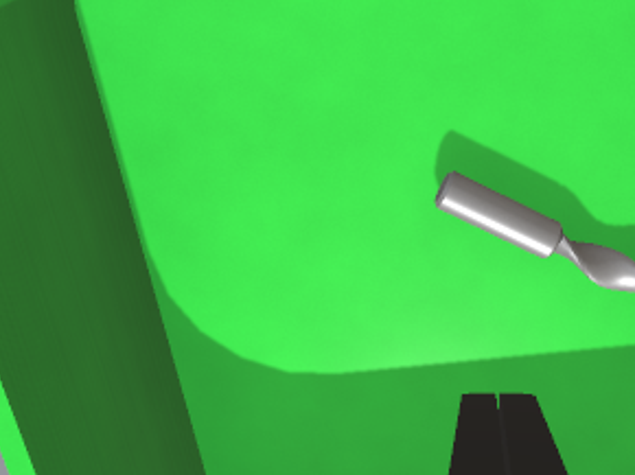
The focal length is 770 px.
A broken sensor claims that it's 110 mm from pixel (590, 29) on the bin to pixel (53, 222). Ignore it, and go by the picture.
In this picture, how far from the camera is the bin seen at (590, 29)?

~211 mm

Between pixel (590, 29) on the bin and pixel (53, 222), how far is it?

~157 mm

